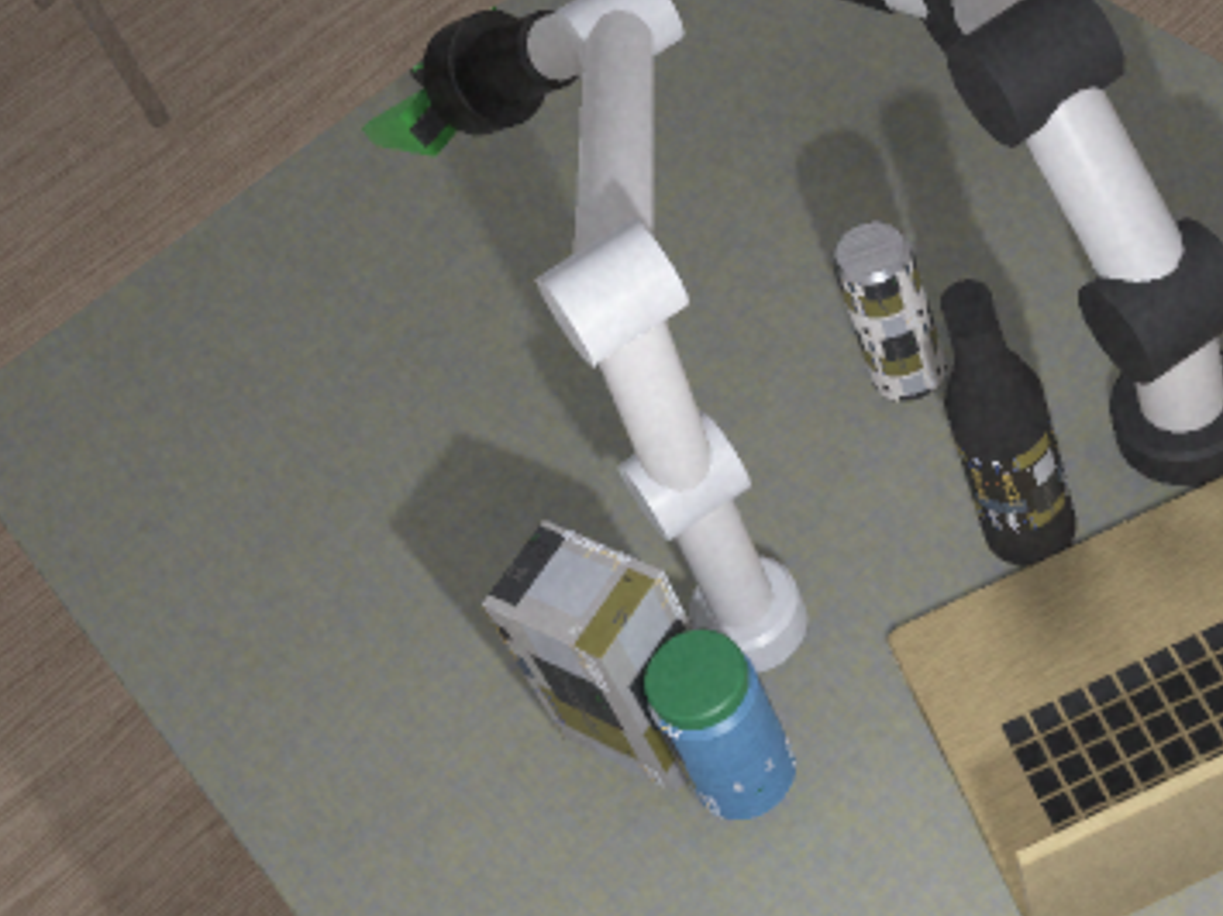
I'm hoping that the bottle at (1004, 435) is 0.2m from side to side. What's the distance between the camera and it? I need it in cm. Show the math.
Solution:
True size ≈ 5.5 cm
Endpoints: (956, 434), (1045, 407)
Size in the image = √((1045 − 956)² + (434 − 407)²) = 93 px
Focal length ≈ 2270 px
Distance from the camera = focal length × true size / size in the image = 2270 × 5.5 / 93 = 134.2 cm
